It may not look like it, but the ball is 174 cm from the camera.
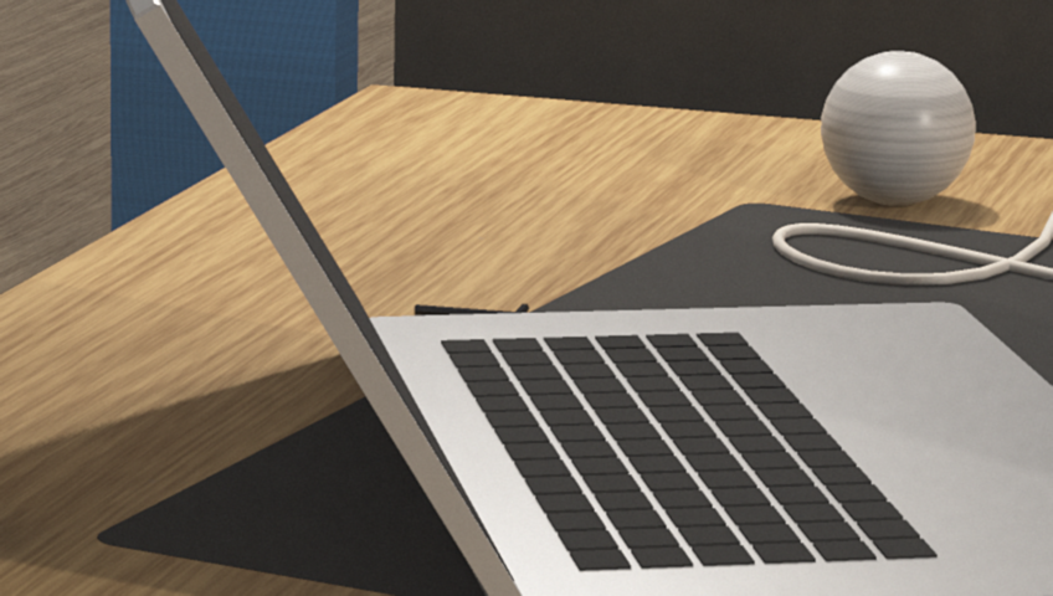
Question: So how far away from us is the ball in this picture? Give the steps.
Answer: Distance from the camera ≈ 174.0 cm (your figure)
So the depth is 174.0 cm.
